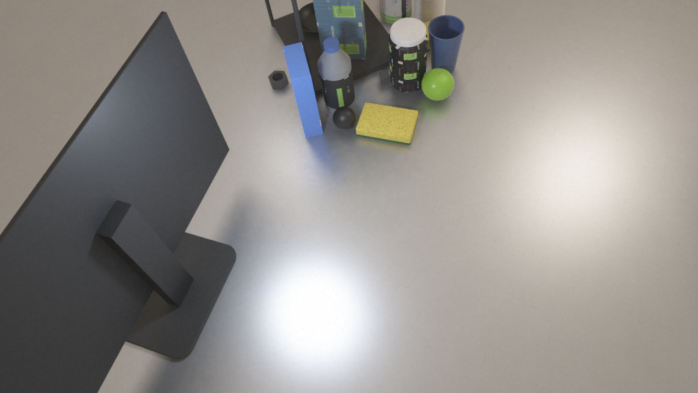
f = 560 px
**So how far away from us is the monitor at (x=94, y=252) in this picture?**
~30.5 inches.

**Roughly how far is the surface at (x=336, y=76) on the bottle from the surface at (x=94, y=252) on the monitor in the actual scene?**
~21.9 inches.

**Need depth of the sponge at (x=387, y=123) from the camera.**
~44.9 inches.

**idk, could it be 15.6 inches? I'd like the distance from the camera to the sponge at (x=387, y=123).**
~44.9 inches.

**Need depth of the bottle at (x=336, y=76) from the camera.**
~43.2 inches.

